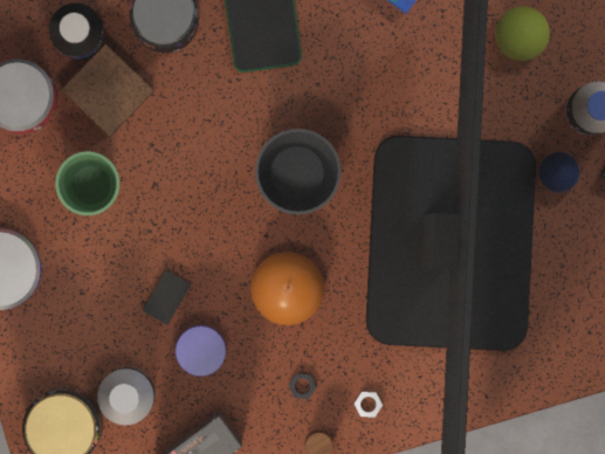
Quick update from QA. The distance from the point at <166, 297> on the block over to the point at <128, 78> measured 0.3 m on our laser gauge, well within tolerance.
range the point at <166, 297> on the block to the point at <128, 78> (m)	0.3
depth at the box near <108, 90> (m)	5.72
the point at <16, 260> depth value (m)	5.72
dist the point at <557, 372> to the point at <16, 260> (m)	0.75
